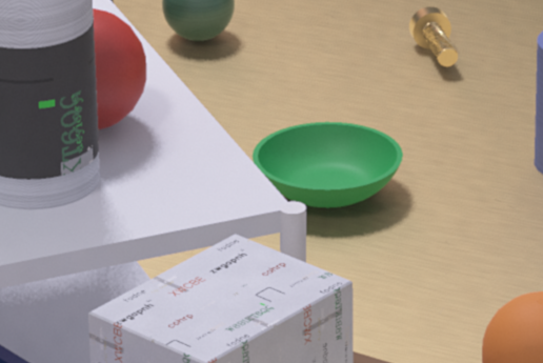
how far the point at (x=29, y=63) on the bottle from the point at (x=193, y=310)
0.17m
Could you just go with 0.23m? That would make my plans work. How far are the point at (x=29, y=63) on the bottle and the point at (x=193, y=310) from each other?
0.17m
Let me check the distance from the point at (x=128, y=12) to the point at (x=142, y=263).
0.32m
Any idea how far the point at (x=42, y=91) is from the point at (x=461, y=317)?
0.32m
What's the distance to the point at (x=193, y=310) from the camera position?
1.42m
